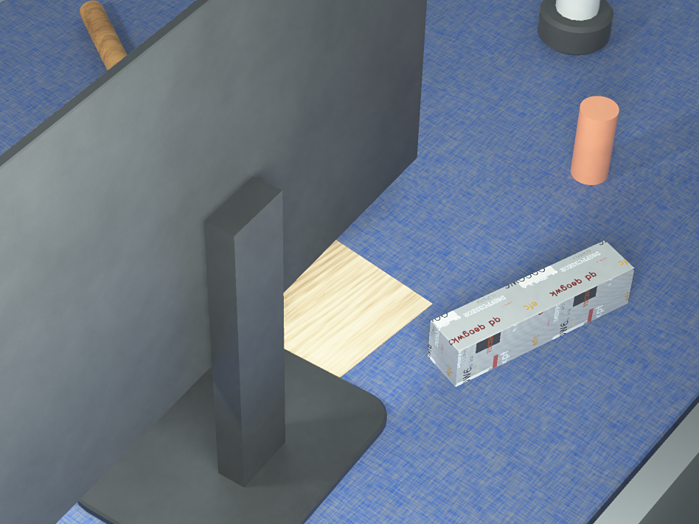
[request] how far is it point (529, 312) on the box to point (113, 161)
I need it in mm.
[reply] 500 mm
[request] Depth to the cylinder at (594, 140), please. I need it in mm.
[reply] 1540 mm
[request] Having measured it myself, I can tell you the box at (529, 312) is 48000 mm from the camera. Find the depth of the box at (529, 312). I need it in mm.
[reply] 48000 mm can't be right. It looks like about 1397 mm.
